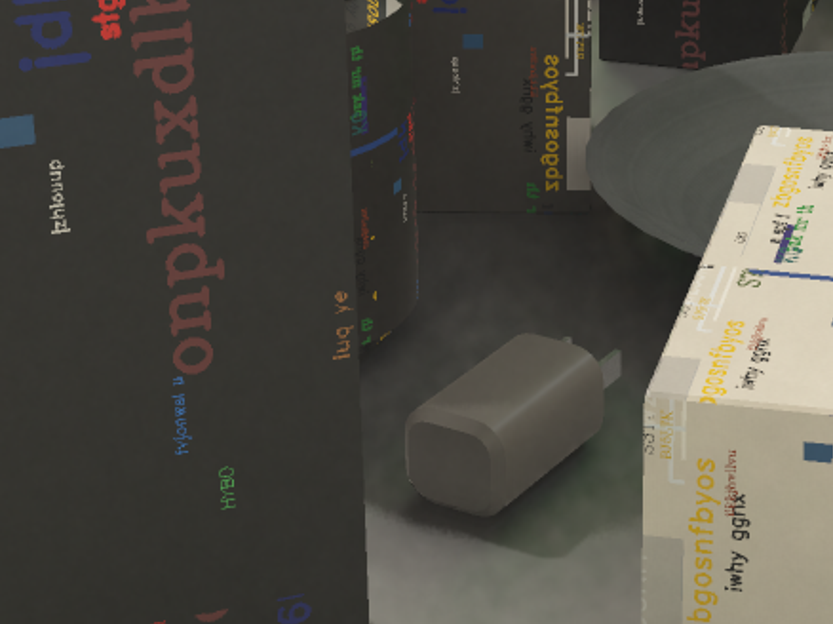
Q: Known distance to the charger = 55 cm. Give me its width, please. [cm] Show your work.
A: Distance = 55.0 cm, as given
Edges: (475, 366), (554, 464)
Span in pixels = √((554 − 475)² + (464 − 366)²) = 126 px
Focal length ≈ 2890 px
Real span = distance × span in pixels / focal length = 55.0 × 126 / 2890 = 2.4 cm
